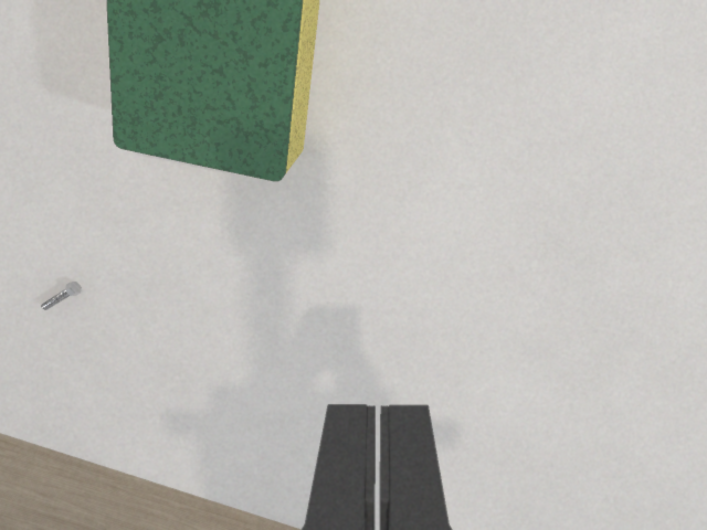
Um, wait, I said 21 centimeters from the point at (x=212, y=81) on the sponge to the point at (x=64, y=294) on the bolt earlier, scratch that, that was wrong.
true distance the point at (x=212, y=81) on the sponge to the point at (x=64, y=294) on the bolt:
16 centimeters
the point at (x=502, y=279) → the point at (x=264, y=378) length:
14 centimeters
